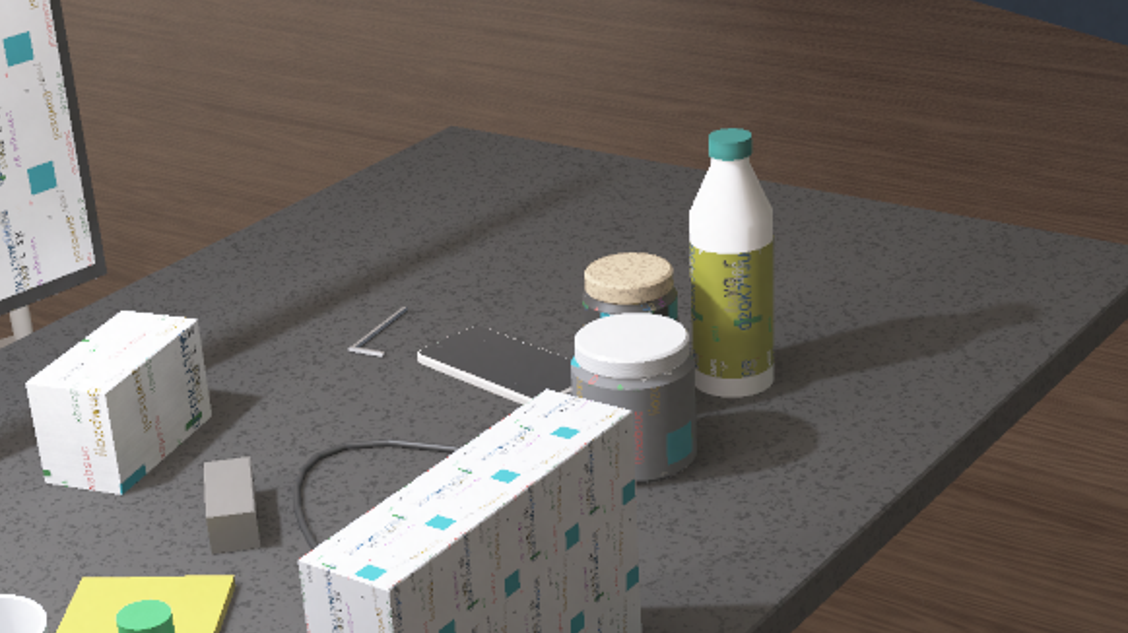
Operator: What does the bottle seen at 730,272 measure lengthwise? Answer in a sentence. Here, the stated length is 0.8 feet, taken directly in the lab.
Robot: The longest visible dimension of the bottle seen at 730,272 is 0.8 feet.
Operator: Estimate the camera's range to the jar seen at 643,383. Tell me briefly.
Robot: The depth at the jar seen at 643,383 is 5.5 feet.
